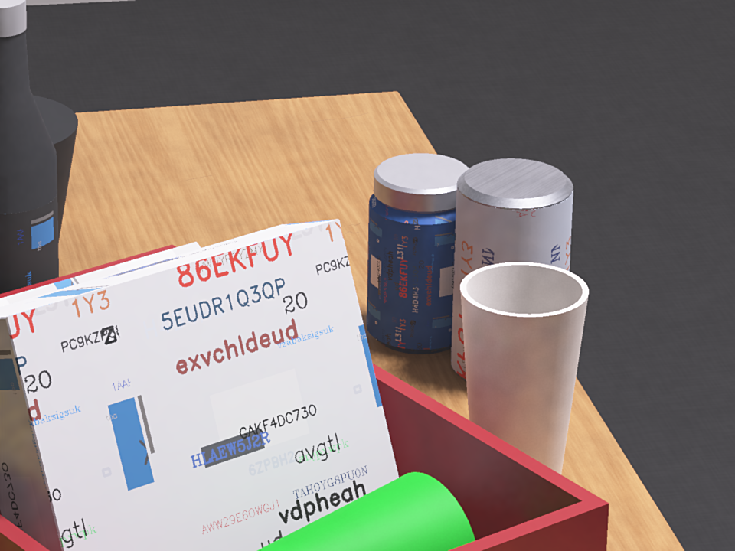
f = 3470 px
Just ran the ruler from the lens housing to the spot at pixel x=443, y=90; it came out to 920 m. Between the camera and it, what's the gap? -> About 4.34 m, going by the photo. Is 920 m a typo?
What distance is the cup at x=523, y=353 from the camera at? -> It's about 1.83 m away.
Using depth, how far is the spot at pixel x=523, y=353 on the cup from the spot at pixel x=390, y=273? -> approx 0.2 m
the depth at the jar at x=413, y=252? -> Maybe 2.01 m.
